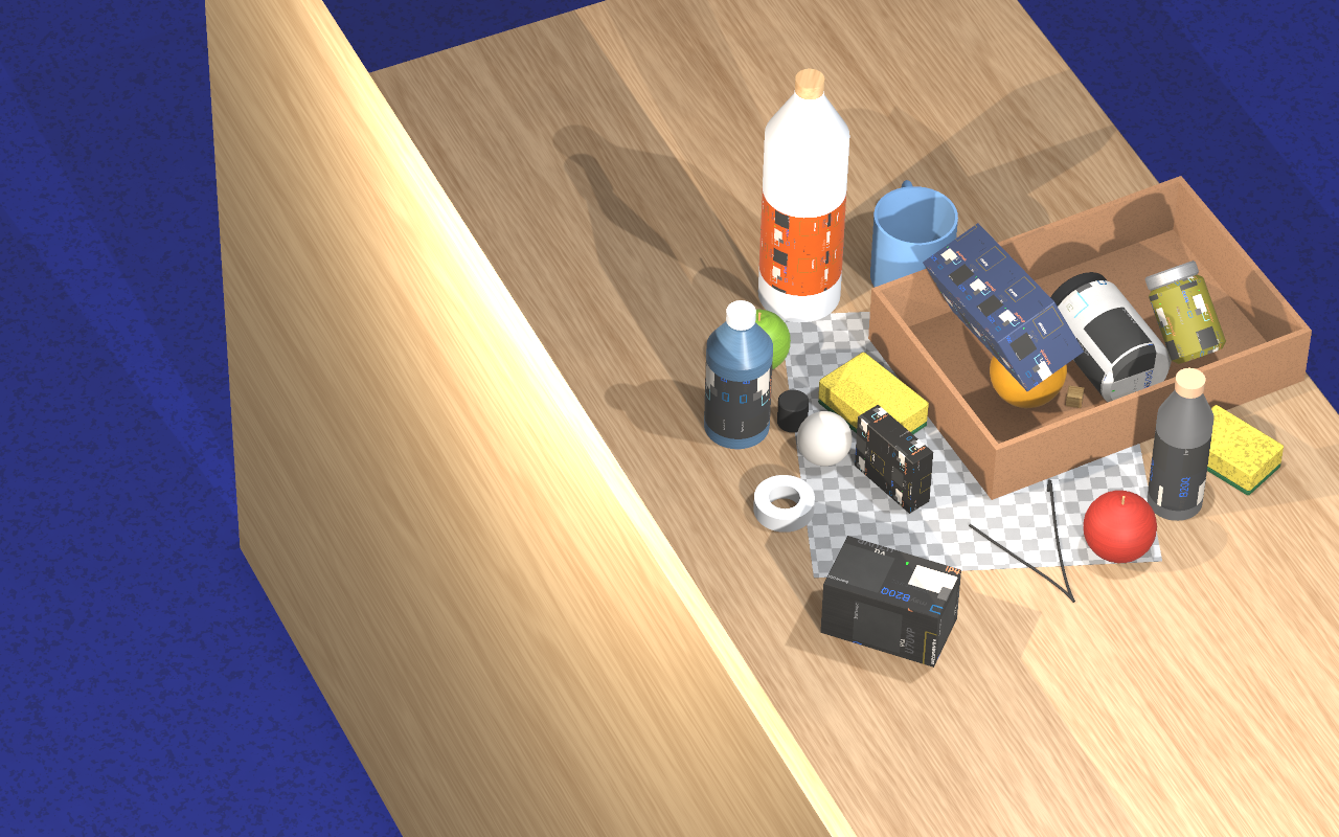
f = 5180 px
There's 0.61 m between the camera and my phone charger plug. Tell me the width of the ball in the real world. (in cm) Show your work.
Distance ≈ 532.1 cm
Opposite edges: (797, 438), (850, 438)
Apparent size = 850 − 797 = 53 px
Real size = distance × apparent size ÷ focal length = 532.1 × 53 ÷ 5180 = 5.4 cm
